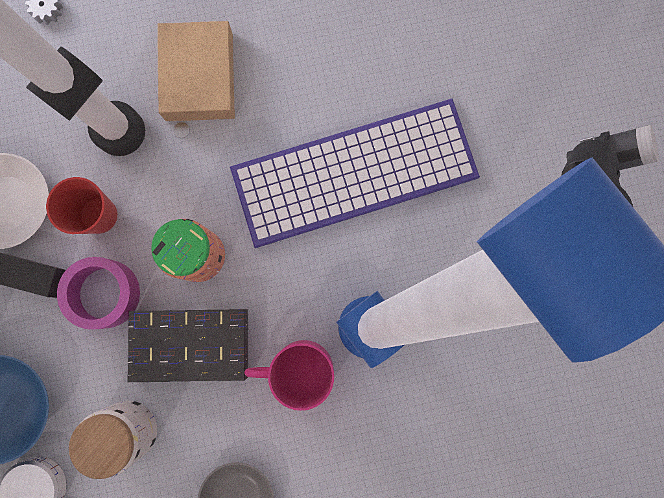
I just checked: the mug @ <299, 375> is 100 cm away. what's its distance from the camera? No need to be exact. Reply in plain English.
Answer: The mug @ <299, 375> has a depth from the camera of 100 cm.
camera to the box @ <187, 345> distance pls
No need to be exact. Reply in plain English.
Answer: The box @ <187, 345> sits 97 cm from the camera.
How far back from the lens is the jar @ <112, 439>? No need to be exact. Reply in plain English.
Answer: The depth of the jar @ <112, 439> is 87 cm.
